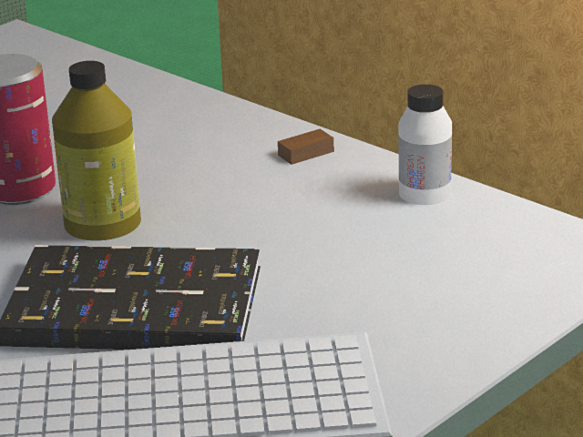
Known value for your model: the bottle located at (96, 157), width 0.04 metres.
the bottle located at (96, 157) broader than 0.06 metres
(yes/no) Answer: No
